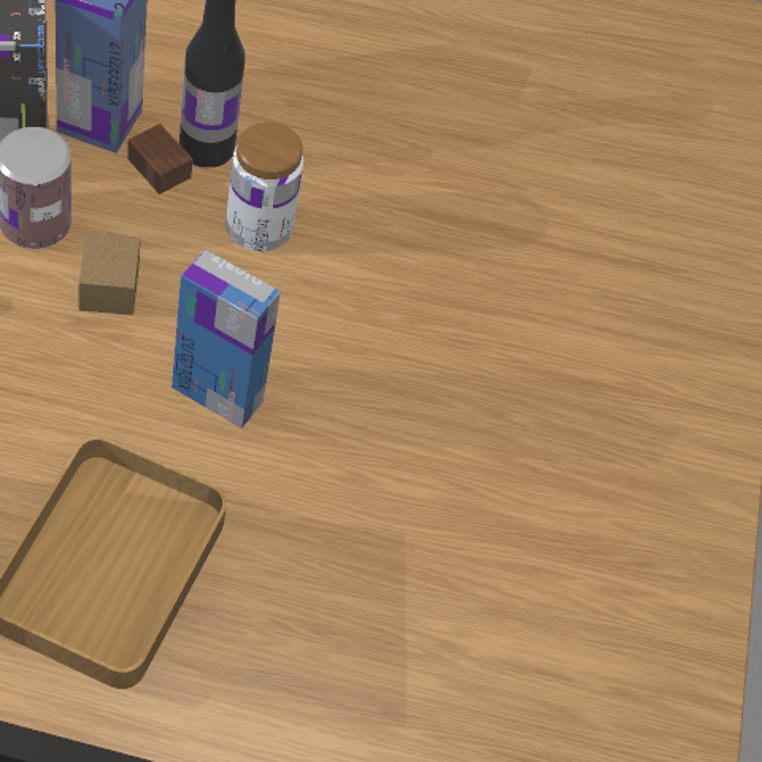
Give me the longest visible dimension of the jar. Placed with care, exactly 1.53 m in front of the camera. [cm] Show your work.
Distance from the camera = 153.0 cm (your figure)
Opposite edges: (258, 250), (272, 122)
Apparent size = sqrt((272 - 258)**2 + (250 - 122)**2) = 129 px
Focal length ~ 1800 px
True size = distance from the camera * apparent size / focal length = 153.0 * 129 / 1800 = 11.0 cm
